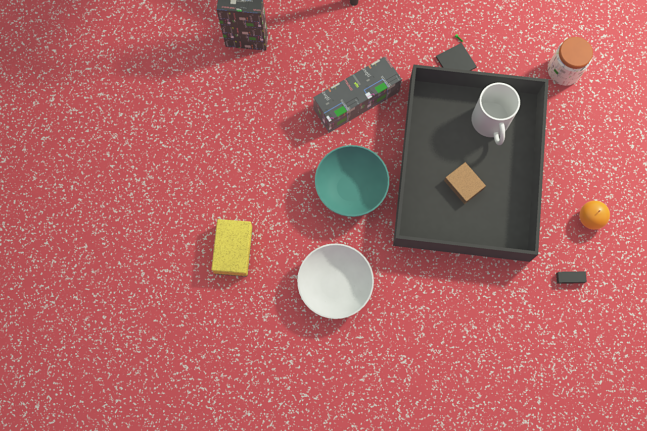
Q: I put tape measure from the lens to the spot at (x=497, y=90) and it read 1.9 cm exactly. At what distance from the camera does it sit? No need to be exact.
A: It looks closer to 1.9 m, so I'd double-check that 1.9 cm.
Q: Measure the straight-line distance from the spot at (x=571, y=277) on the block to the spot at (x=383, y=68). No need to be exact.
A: 0.6 m
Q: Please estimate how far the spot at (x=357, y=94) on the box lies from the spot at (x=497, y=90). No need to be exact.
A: 0.3 m
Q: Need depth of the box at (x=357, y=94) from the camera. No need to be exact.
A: 1.9 m
